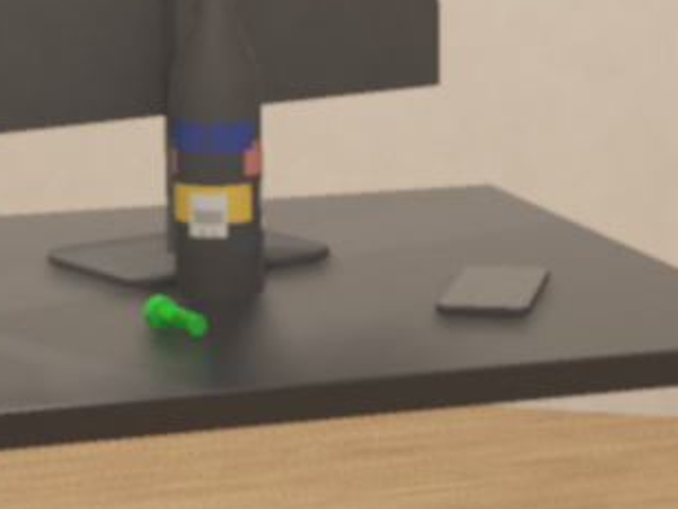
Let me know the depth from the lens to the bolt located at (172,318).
approx. 1.77 m
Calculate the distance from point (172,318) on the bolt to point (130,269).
approx. 0.22 m
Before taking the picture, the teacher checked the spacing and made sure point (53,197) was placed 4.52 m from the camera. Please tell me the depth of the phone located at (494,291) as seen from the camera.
approx. 1.88 m
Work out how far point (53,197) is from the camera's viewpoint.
4.52 m
